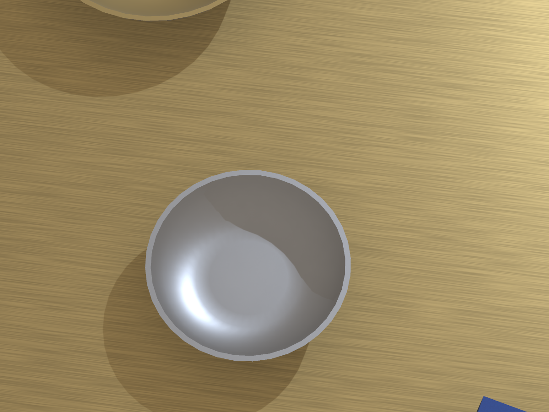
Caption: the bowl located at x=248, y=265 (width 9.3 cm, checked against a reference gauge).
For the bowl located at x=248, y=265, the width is 9.3 cm.
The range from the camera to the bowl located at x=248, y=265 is 70.8 cm.
